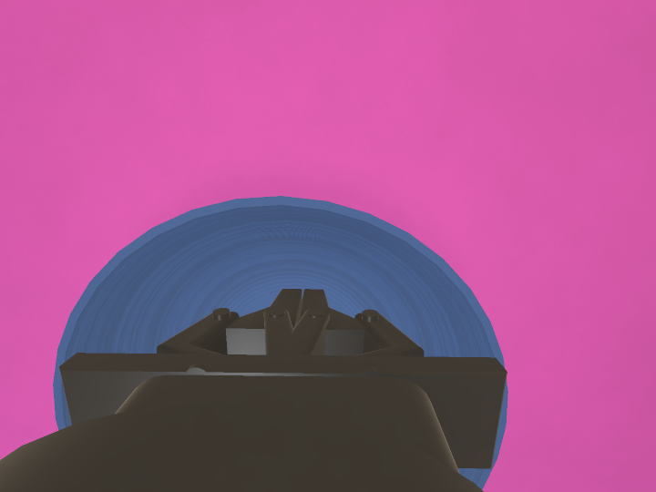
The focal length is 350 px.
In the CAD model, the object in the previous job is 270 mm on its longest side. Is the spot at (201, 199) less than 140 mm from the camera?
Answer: Nope
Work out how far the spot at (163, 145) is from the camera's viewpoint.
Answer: 161 mm
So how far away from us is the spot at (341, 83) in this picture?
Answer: 156 mm
